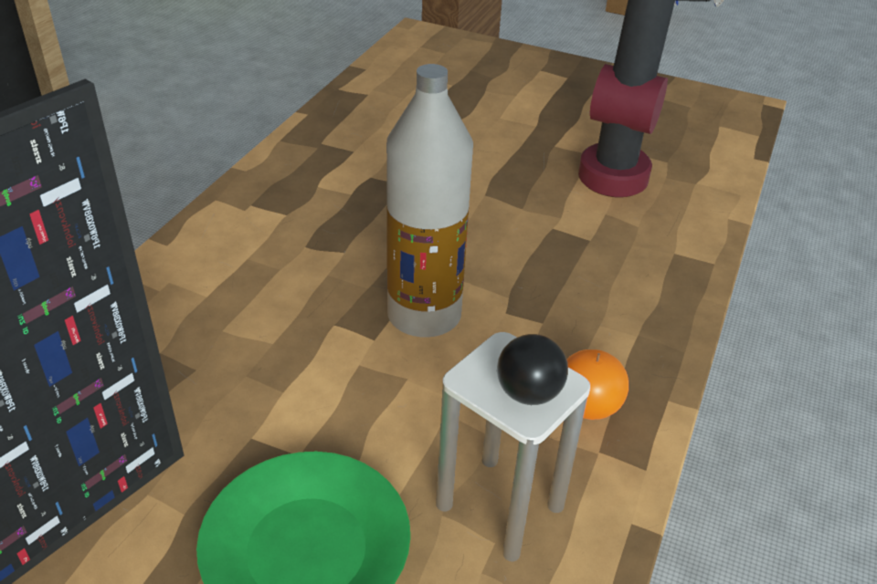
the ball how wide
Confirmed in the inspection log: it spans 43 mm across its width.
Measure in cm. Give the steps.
True size ≈ 4.3 cm (given)
There's nothing to calculate: the width is 4.3 cm.
